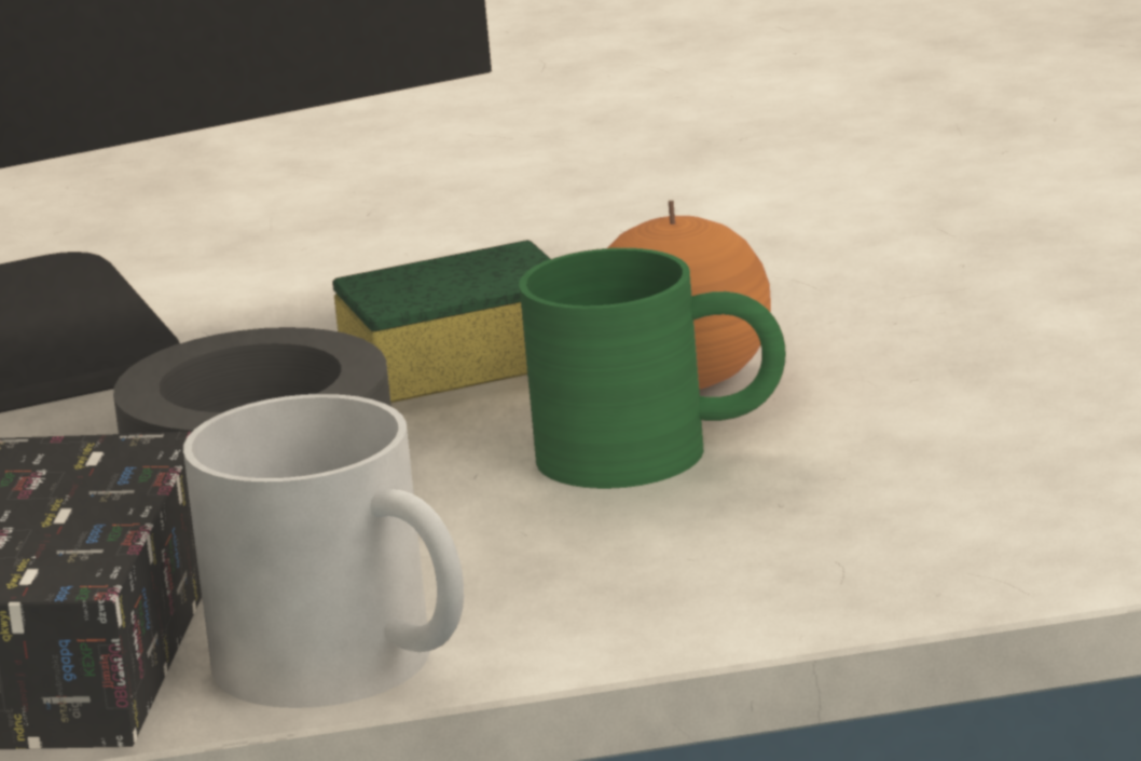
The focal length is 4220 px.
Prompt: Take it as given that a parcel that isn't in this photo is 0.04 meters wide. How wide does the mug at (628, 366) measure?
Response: 0.11 meters

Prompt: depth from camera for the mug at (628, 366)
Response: 1.7 meters

